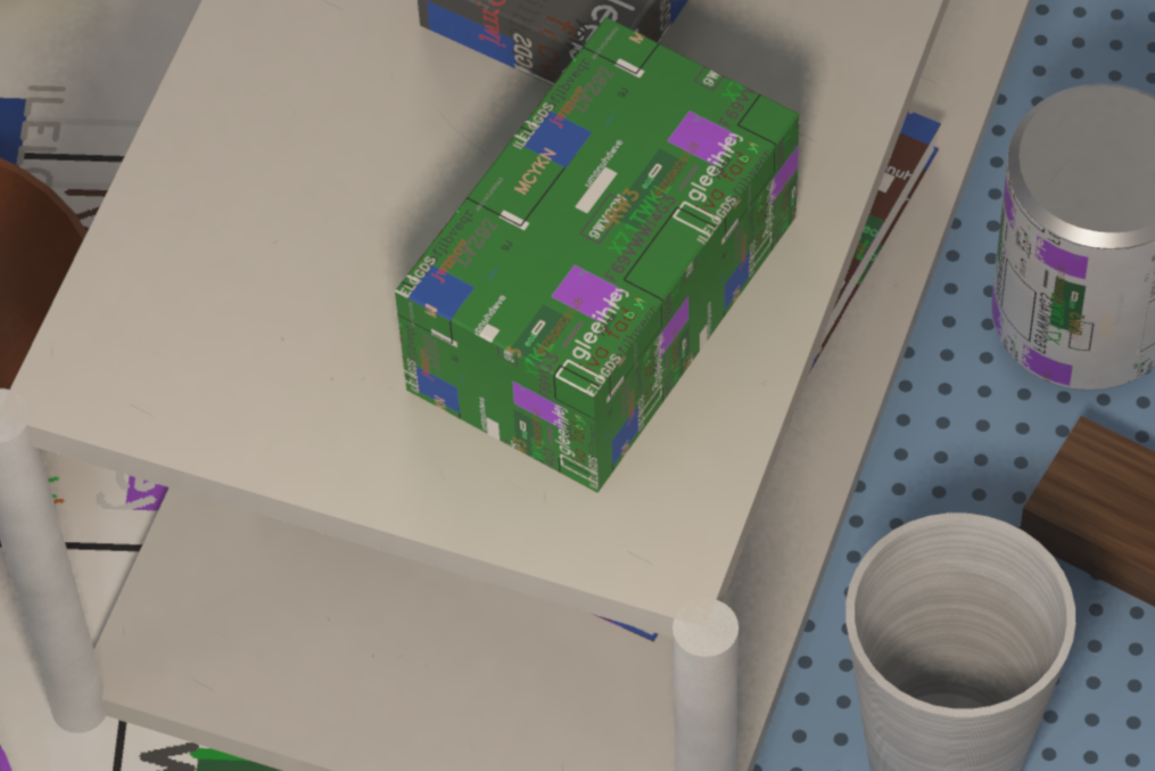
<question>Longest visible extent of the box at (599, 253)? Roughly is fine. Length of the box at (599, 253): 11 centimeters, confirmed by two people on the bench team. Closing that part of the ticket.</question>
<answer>11 centimeters</answer>
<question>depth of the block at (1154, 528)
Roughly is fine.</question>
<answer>123 centimeters</answer>
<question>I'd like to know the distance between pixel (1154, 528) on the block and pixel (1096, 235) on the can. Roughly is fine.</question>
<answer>9 centimeters</answer>
